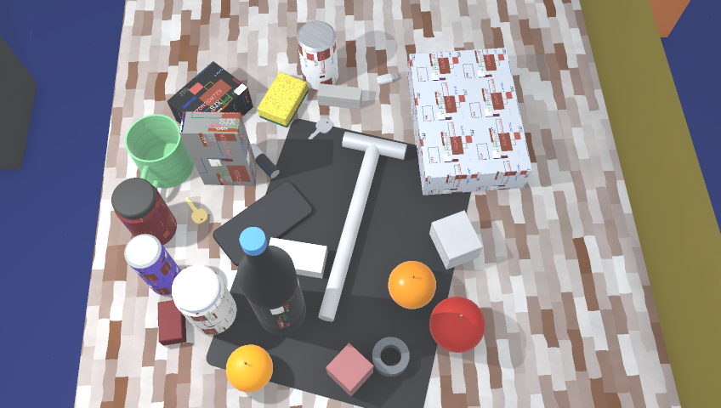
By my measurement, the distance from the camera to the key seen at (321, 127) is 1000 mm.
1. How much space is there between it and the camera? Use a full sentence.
Seen from the camera, the key seen at (321, 127) lies at a depth of 1000 mm.
